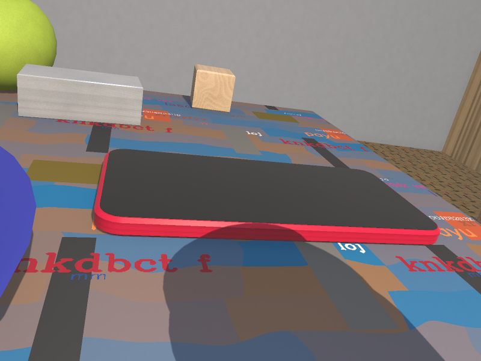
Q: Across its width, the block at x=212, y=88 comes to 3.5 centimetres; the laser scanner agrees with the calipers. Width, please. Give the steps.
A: True size ≈ 3.5 cm, as given
There's nothing to calculate: the width is 3.5 cm.
